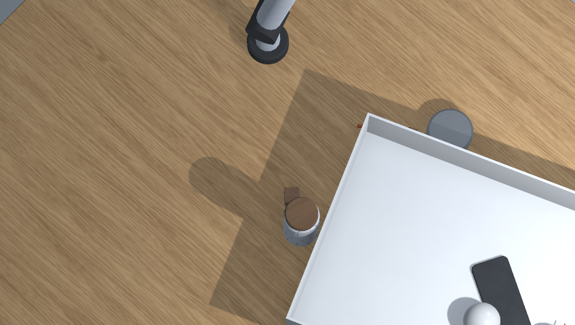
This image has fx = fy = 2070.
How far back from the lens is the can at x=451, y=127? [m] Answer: 3.79 m
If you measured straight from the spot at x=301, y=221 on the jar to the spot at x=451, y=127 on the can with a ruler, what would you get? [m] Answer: 0.36 m
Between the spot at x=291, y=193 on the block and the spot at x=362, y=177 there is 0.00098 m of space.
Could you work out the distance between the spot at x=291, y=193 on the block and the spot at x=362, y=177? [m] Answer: That 0.00098 m doesn't fit this picture. I'd estimate 0.14 m.
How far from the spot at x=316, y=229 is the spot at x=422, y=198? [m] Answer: 0.23 m
